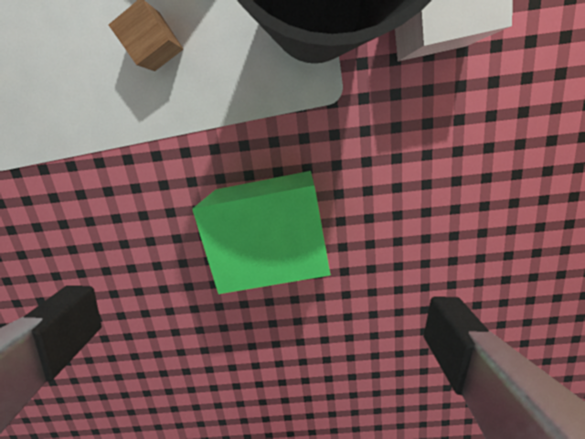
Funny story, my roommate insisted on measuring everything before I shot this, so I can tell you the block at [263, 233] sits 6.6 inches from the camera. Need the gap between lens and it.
6.6 inches
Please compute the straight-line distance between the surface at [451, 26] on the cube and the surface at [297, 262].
5.4 inches
